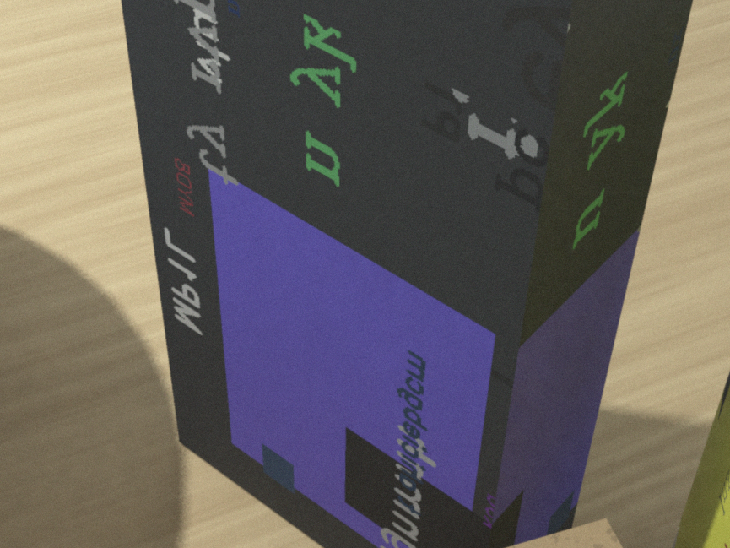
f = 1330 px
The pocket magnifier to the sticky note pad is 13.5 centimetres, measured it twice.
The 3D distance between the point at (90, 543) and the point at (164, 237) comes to 7.7 centimetres.
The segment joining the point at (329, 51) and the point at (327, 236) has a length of 3.8 centimetres.
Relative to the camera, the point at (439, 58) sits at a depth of 18.2 centimetres.
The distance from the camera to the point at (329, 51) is 19.6 centimetres.
